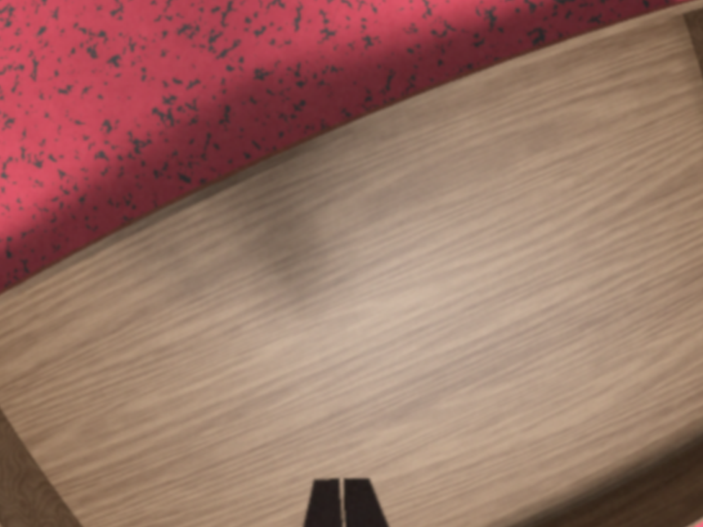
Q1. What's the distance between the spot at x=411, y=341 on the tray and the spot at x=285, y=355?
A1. 4.6 cm

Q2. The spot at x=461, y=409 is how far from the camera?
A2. 21.8 cm

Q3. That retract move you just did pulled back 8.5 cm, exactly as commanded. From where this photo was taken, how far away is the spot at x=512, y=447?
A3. 22.4 cm

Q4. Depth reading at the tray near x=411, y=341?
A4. 20.9 cm

